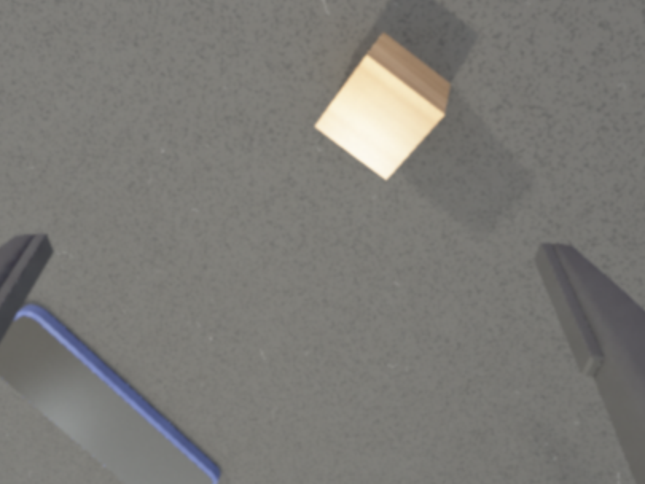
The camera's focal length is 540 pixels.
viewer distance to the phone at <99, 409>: 0.34 m
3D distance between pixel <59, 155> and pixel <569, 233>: 0.22 m
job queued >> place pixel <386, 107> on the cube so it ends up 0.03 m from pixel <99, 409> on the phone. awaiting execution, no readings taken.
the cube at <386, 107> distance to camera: 0.16 m
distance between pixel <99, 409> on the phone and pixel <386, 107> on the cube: 0.28 m
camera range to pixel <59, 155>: 0.24 m
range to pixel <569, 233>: 0.2 m
